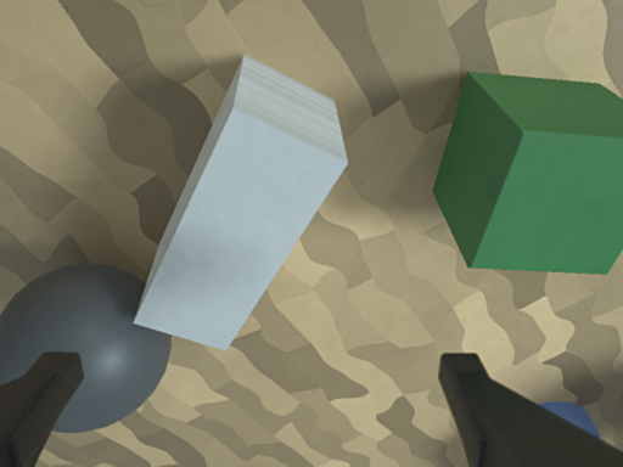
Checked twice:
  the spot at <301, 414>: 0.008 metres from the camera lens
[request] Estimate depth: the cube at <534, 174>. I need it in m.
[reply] About 0.136 metres.
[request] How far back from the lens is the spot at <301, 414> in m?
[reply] It looks closer to 0.285 metres, so I'd double-check that 0.008 metres.
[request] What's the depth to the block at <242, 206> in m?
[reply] About 0.141 metres.
